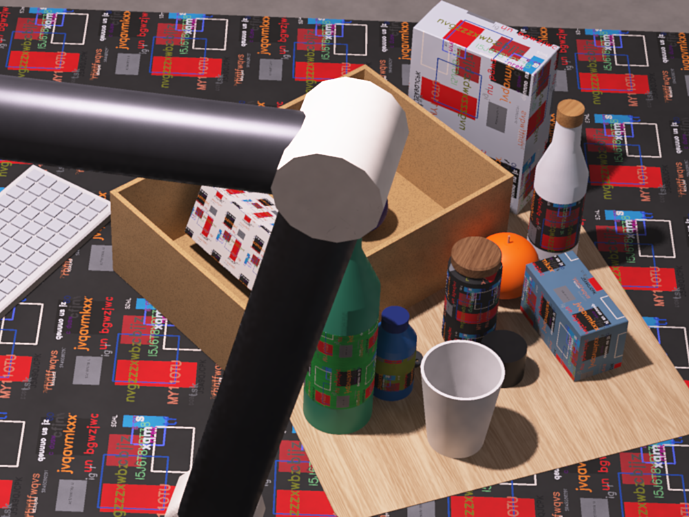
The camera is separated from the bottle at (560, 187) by 2.57 metres.
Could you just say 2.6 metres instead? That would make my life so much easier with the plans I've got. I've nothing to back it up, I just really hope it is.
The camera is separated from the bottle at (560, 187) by 2.57 metres.
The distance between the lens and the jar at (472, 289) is 2.5 metres.
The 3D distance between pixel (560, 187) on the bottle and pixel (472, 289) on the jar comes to 0.17 metres.
